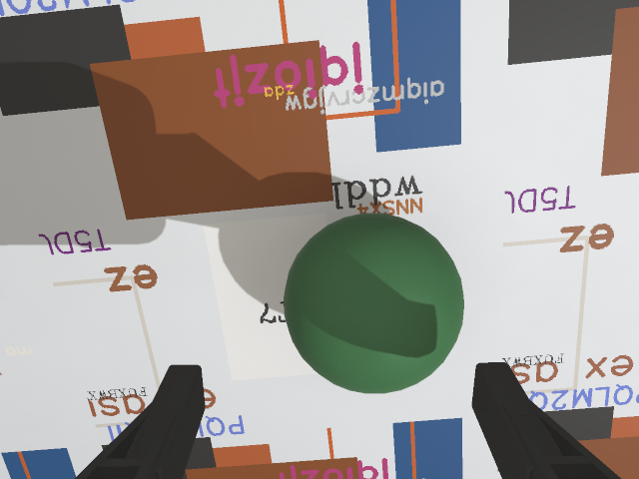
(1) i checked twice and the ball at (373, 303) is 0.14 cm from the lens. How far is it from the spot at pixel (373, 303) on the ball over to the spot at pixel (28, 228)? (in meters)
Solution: 0.132 meters
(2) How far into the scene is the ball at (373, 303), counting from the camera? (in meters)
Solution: About 0.139 meters, going by the photo. Is 0.14 cm a typo?
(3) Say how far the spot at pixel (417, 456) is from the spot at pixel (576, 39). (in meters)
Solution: 0.172 meters
